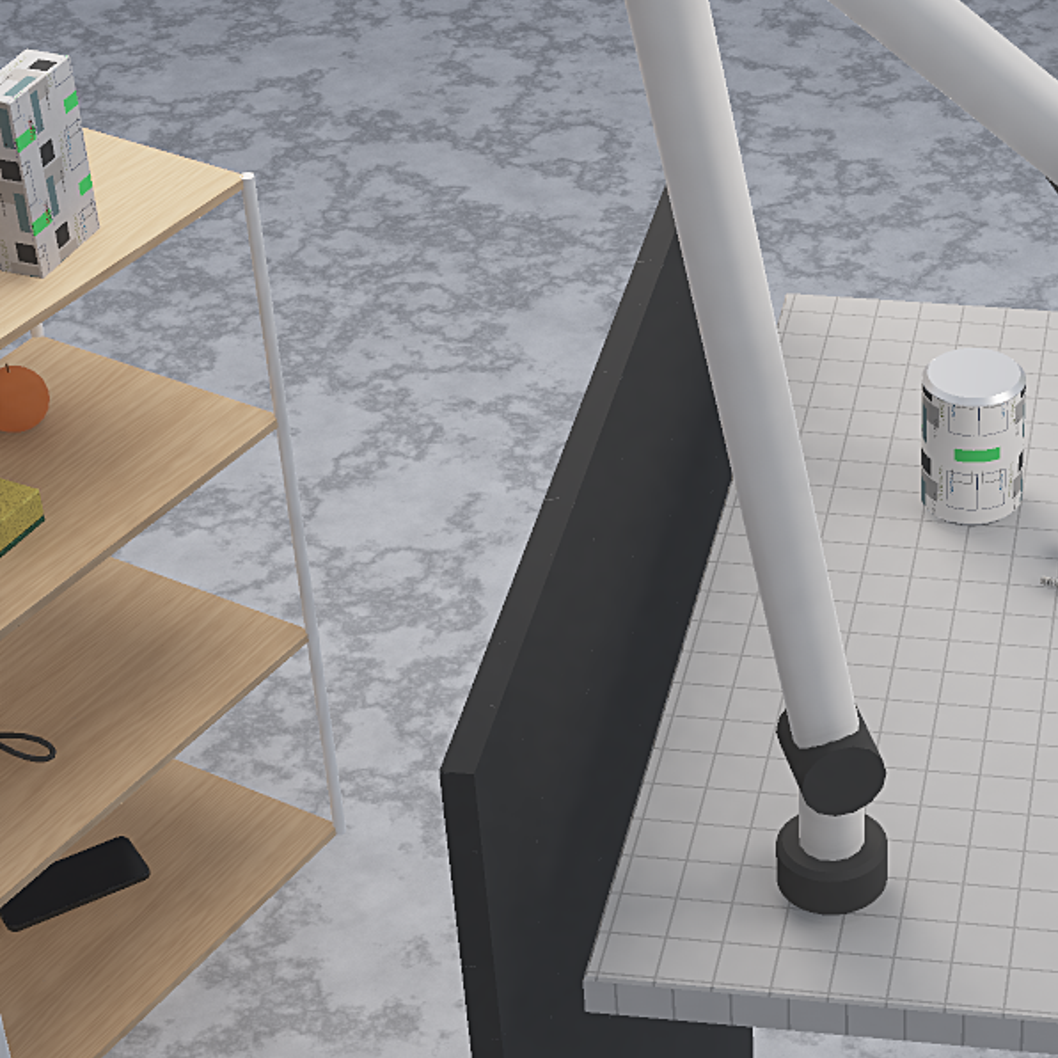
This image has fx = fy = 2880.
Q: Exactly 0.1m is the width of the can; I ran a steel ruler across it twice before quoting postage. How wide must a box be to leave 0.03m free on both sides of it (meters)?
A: 0.16m
